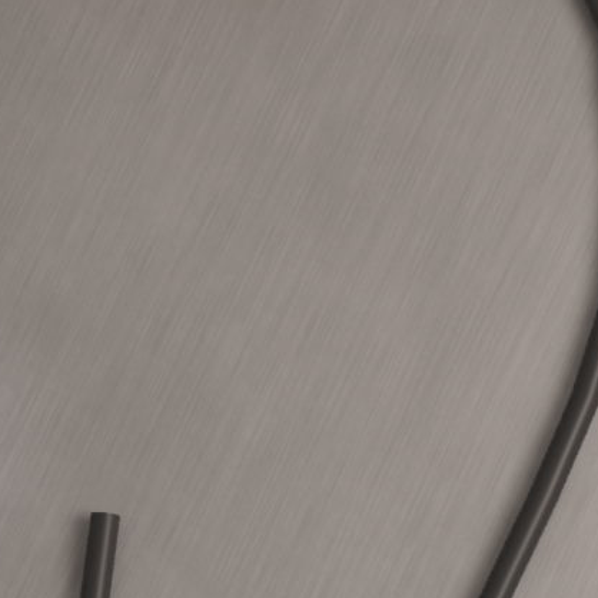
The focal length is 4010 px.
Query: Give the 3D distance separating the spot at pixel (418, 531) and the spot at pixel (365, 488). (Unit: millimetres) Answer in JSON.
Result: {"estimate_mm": 13}
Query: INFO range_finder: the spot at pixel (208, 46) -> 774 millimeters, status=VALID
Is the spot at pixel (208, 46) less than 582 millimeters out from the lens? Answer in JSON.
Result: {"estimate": false}
